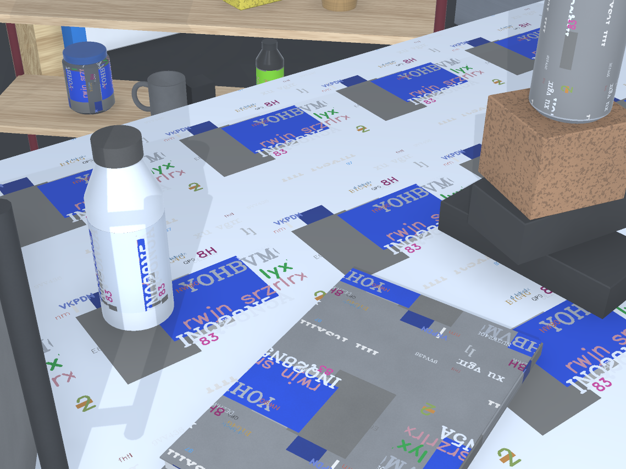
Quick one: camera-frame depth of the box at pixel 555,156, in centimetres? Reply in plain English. It's roughly 56.3 centimeters from the lens.
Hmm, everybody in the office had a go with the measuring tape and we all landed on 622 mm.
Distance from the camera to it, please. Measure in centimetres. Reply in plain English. 62.2 centimeters, going by the figure you gave.
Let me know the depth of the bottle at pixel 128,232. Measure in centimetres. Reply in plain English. The camera is 59.7 centimeters from the bottle at pixel 128,232.
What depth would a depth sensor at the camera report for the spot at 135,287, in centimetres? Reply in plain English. It's 62.4 centimeters away.
